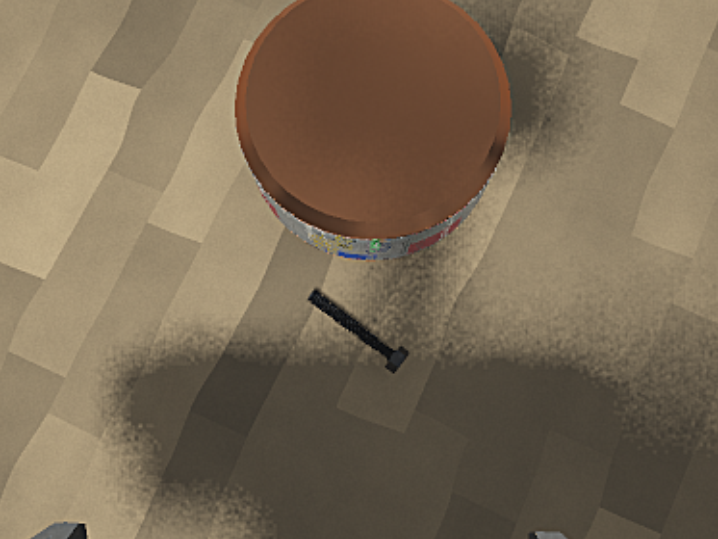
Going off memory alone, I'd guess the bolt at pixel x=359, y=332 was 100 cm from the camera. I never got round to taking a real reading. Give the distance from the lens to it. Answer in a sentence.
Along the camera's viewing axis, the bolt at pixel x=359, y=332 is 21.7 cm out.
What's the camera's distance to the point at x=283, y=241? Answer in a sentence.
The distance between the lens and the point at x=283, y=241 is 23 cm.
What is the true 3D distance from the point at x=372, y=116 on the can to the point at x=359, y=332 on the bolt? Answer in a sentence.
The segment joining the point at x=372, y=116 on the can and the point at x=359, y=332 on the bolt has a length of 6.8 cm.
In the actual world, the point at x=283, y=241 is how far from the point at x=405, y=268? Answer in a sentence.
Measured point to point, the point at x=283, y=241 and the point at x=405, y=268 are 4.3 cm apart.
